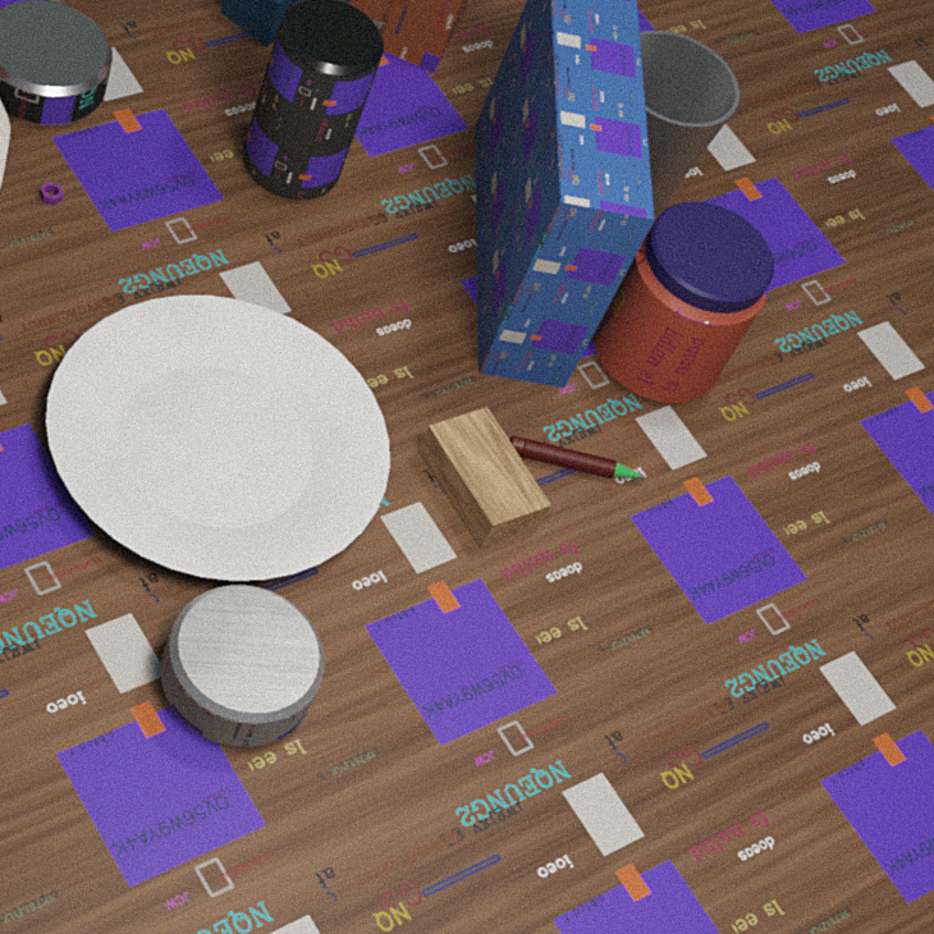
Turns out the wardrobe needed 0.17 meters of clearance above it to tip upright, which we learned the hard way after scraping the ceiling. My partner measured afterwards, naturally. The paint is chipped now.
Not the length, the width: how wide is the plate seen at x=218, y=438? Approx. 0.2 meters.
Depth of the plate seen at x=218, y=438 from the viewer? Approx. 1.28 meters.
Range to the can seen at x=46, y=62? Approx. 1.38 meters.
